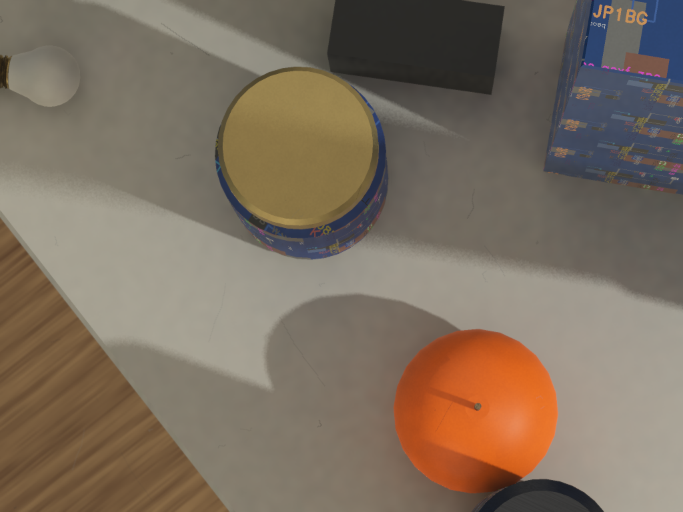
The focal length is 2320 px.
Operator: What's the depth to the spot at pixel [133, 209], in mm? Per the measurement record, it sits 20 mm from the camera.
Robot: That 20 mm doesn't fit this picture. I'd estimate 953 mm.
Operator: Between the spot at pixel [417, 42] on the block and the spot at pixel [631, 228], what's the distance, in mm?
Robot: About 118 mm
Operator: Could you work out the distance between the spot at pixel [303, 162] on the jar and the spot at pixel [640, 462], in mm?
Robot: About 196 mm
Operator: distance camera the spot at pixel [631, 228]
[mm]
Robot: About 945 mm
